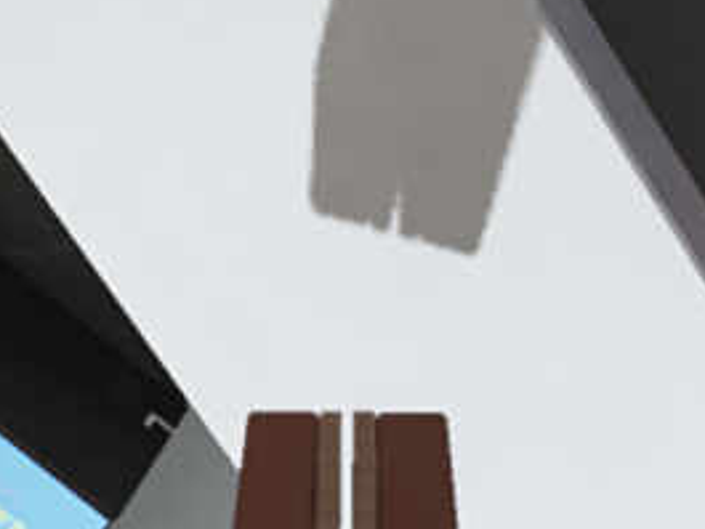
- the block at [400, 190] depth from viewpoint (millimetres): 119
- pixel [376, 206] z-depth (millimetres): 120
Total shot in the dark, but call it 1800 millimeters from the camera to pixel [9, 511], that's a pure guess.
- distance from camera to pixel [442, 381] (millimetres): 125
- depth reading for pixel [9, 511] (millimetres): 160
